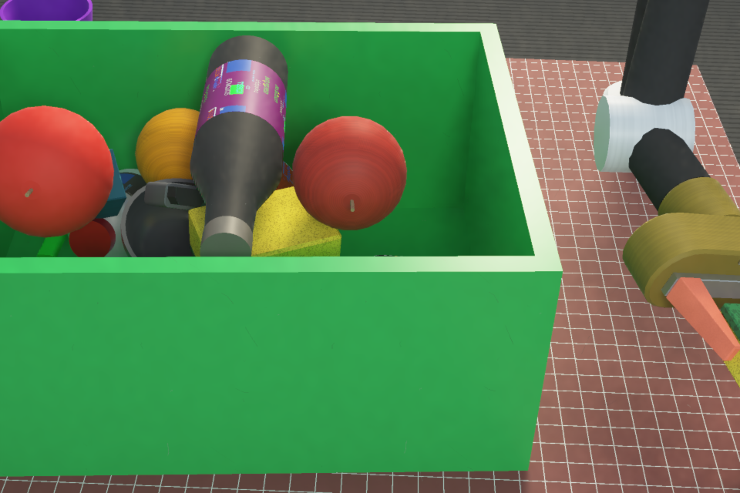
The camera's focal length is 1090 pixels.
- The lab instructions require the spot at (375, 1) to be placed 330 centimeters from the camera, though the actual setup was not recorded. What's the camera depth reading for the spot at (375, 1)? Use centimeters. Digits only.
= 317.7
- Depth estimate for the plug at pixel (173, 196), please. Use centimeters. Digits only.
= 72.1
